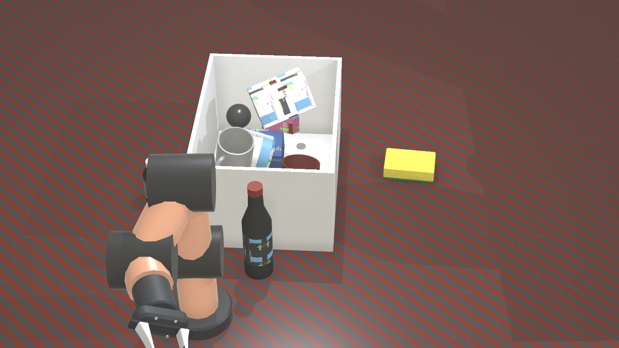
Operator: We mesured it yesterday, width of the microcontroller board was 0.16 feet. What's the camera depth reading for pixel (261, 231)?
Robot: Approximately 6.8 feet.
